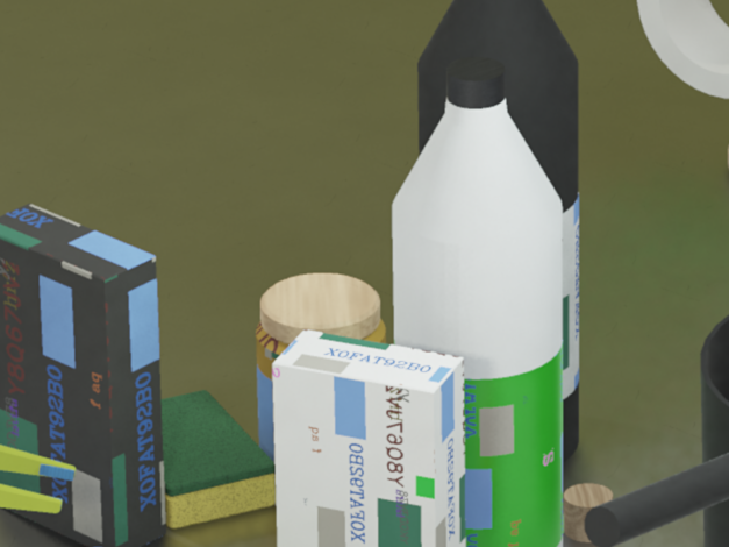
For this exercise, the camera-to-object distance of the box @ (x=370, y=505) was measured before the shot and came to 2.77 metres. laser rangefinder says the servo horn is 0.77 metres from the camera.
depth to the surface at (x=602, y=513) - 2.7 metres
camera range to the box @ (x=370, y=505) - 2.77 metres
